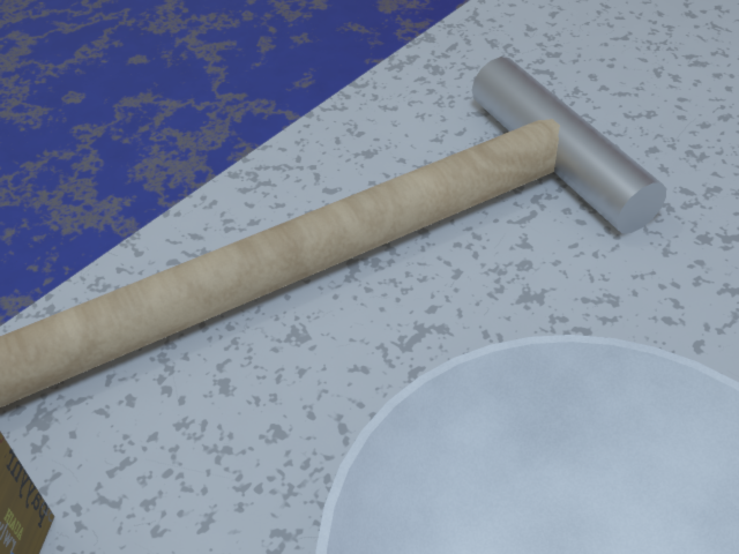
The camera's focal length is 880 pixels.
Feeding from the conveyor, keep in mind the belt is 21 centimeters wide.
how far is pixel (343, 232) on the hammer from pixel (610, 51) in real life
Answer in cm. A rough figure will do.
21

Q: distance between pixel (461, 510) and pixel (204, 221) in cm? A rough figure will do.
18

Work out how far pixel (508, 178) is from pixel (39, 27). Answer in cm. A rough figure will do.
182

